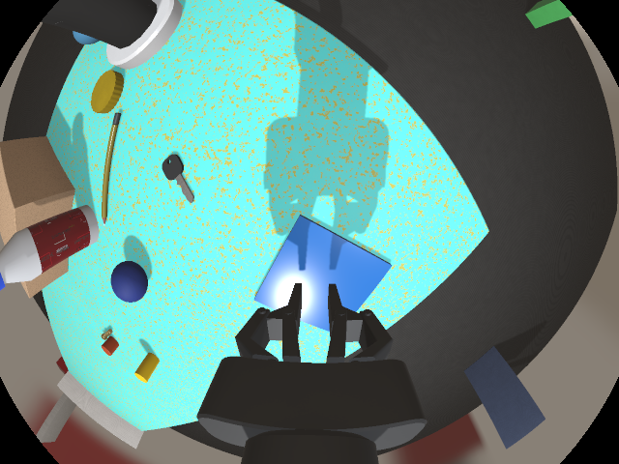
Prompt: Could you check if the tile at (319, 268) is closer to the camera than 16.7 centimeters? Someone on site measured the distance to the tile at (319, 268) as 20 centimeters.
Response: no

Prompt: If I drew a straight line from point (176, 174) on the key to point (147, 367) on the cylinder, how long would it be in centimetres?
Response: 33.2 centimeters

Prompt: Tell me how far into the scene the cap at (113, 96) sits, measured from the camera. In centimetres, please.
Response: 13 centimeters

